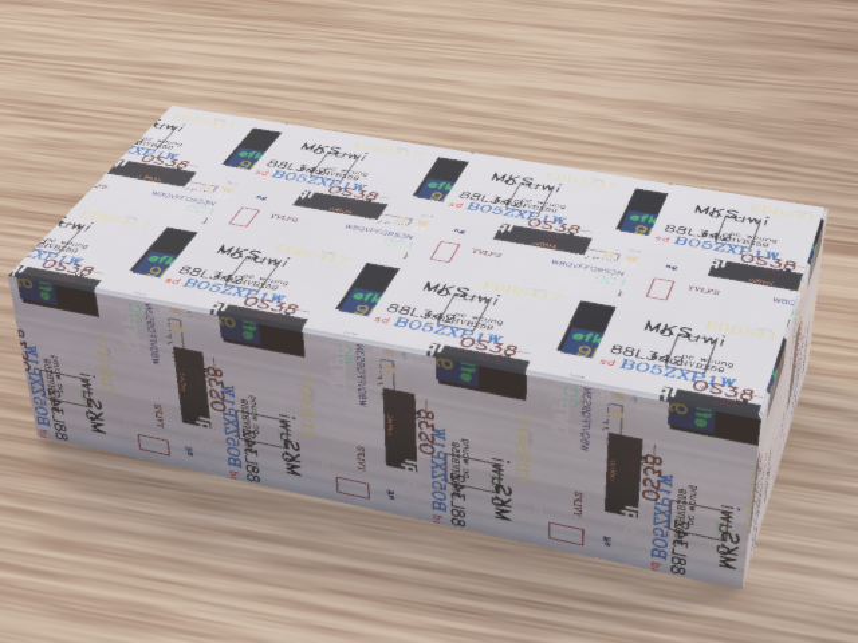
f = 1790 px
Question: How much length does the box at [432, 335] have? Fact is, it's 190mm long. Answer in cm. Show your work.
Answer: True size = 19.0 cm (given)
Answer: 19.0 cm
